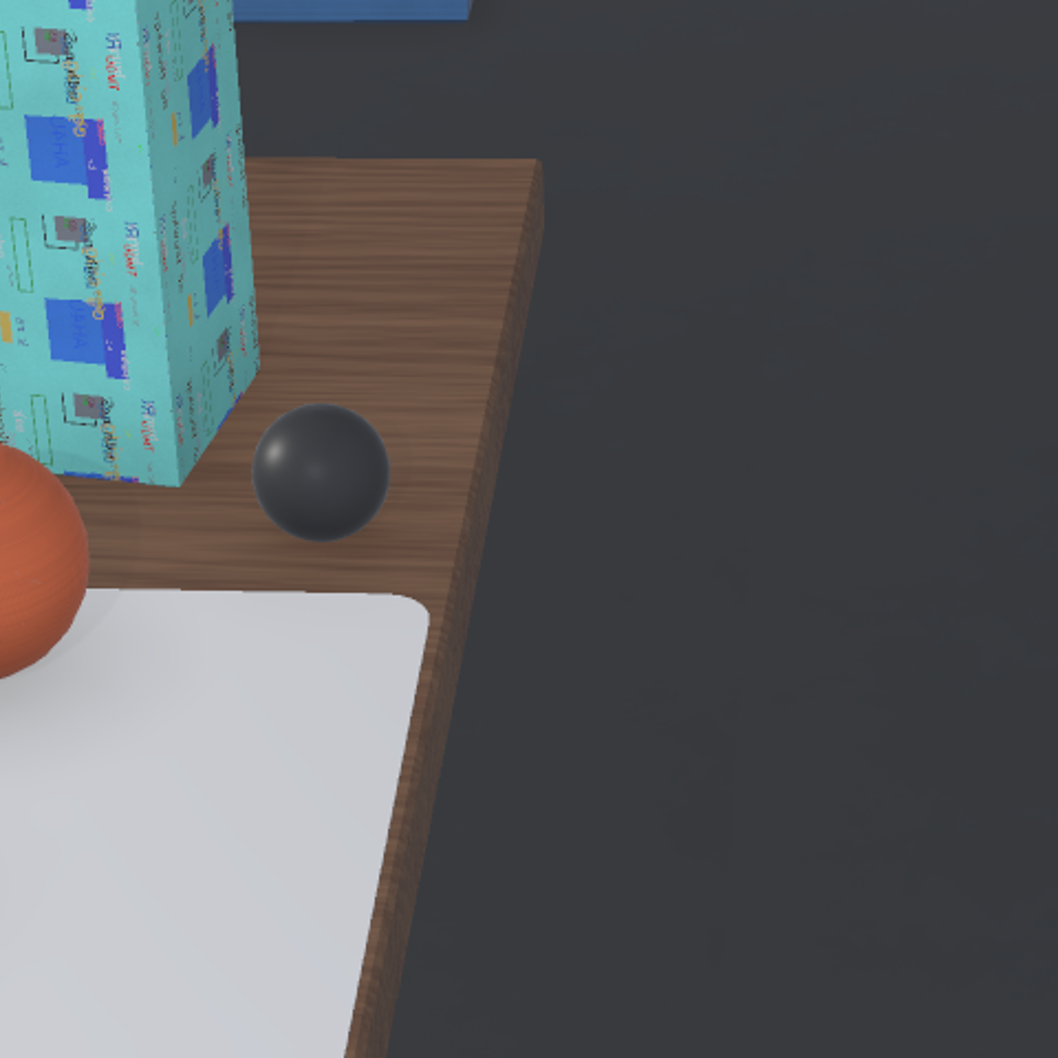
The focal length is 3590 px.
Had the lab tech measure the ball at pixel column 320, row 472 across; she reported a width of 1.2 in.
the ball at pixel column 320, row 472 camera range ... 31.2 in
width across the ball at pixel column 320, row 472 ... 1.2 in
